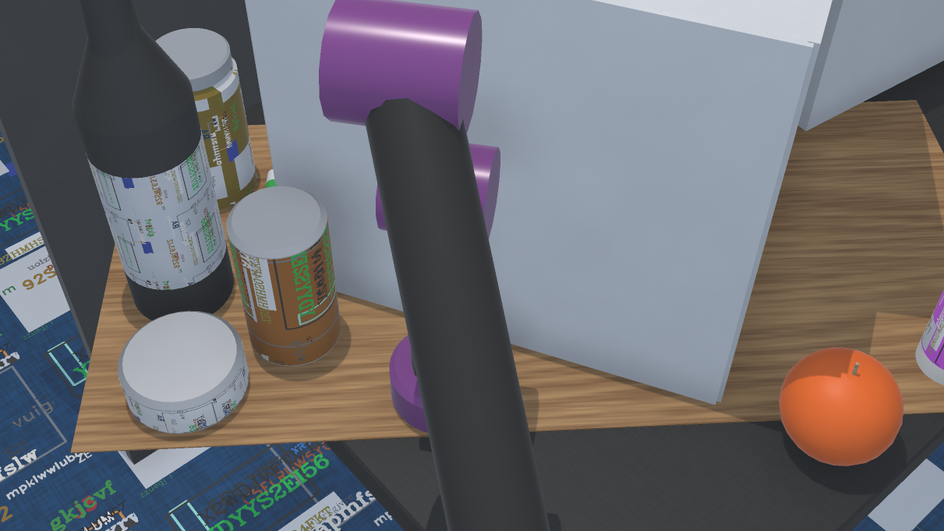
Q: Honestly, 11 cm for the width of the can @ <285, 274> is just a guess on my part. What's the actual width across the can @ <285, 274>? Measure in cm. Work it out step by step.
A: Depth ~ 76.2 cm
Edges: (237, 284), (333, 268)
Span in the image = sqrt((333 - 237)**2 + (284 - 268)**2) = 97 px
Focal length ~ 1140 px
Actual span = depth * span in the image / focal length = 76.2 * 97 / 1140 = 6.5 cm
